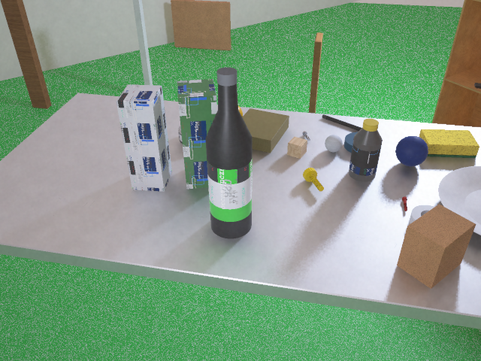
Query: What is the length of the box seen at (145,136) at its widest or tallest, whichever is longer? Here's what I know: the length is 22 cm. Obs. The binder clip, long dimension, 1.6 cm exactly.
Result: 22 cm
